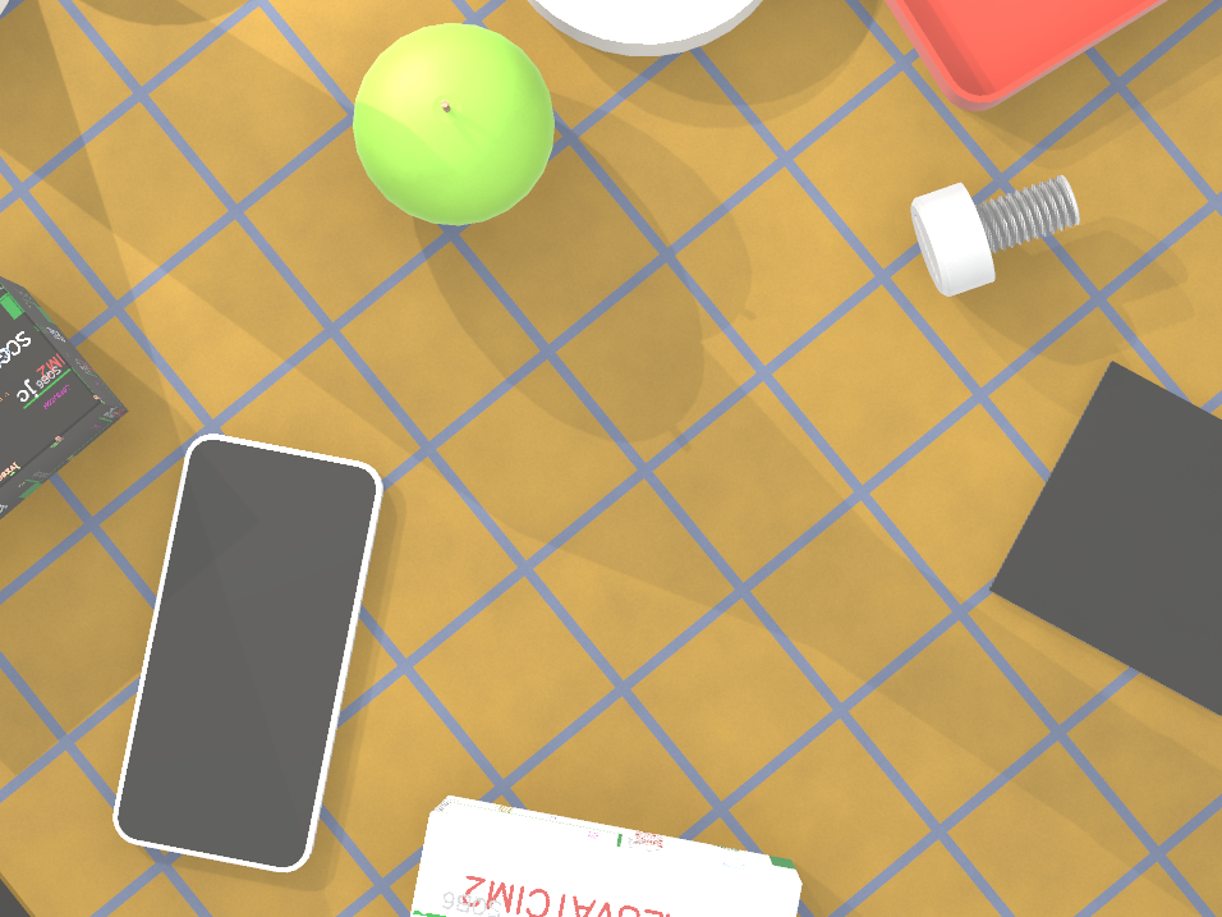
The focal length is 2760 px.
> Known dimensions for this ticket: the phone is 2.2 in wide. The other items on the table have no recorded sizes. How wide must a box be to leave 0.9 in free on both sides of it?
That comes to 4 in.
